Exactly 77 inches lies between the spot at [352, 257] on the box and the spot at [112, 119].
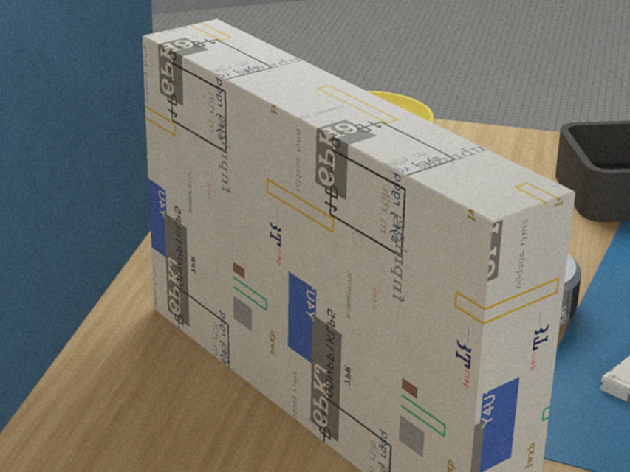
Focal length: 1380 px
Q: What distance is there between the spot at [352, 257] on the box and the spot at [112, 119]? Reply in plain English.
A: 77 inches
